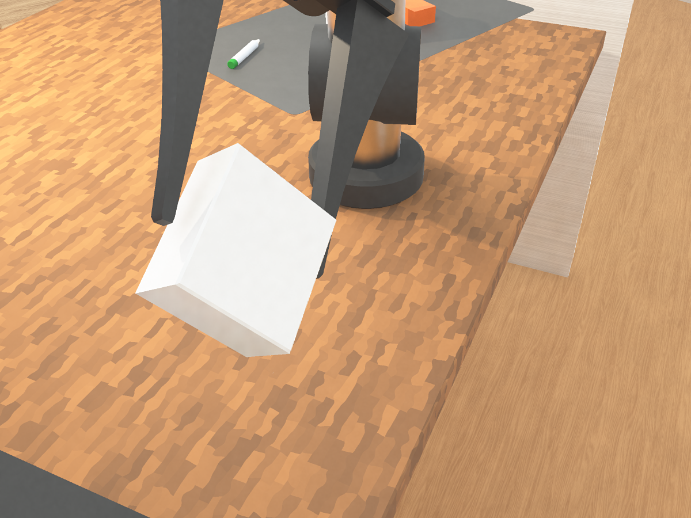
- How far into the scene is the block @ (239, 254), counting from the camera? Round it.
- 9 in
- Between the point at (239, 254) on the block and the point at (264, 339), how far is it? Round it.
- 1 in
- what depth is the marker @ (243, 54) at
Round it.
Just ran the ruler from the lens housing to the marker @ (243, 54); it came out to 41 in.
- 41 in
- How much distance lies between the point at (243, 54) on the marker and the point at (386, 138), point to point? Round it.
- 16 in
